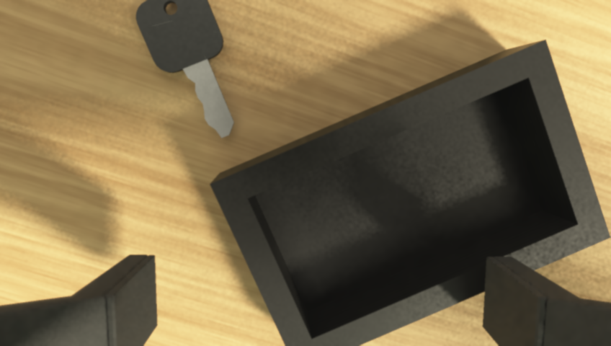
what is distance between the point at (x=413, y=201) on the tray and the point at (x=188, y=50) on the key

3.3 inches.

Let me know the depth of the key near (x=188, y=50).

5.4 inches.

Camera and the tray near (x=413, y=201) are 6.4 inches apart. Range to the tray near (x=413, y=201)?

6.4 inches.

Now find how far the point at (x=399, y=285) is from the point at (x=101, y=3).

5.3 inches.

